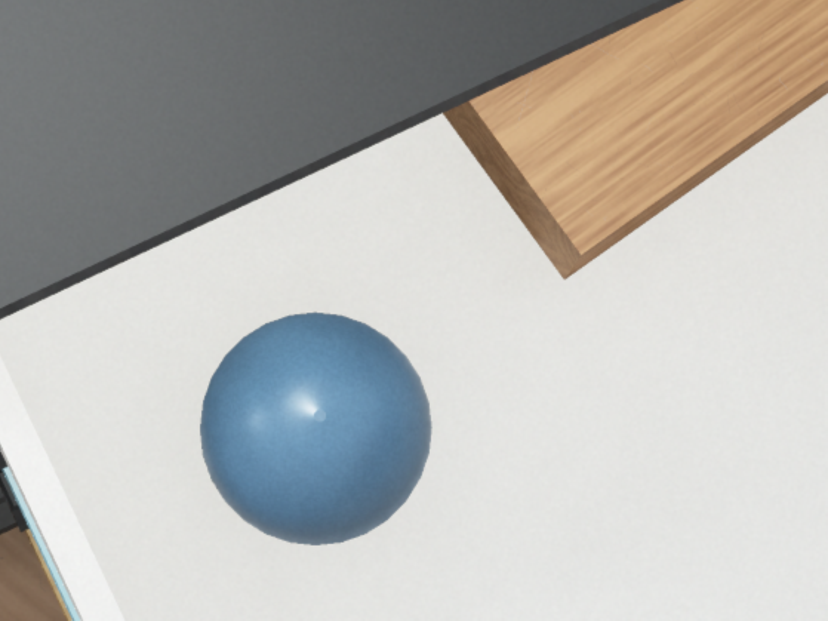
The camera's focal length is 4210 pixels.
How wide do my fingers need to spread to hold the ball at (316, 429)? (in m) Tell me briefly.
Edge to edge, the ball at (316, 429) spans 0.05 m.
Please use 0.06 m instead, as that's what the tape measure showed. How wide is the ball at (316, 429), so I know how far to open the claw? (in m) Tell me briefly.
For the ball at (316, 429), the width is 0.06 m.
